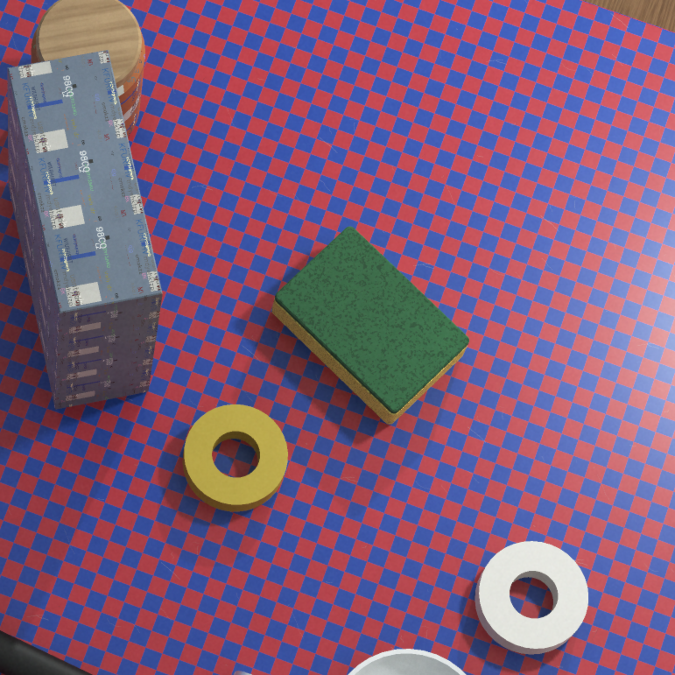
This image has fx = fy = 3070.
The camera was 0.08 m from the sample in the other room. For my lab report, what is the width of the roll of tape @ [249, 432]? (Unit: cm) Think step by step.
Depth: about 202.9 cm
Edge pixels: (185, 448), (285, 468)
Span in pixels = sqrt((285 - 185)^2 + (468 - 448)^2) = 102 px
Real span = depth * span in pixels / focal length = 202.9 * 102 / 3070 = 6.7 cm
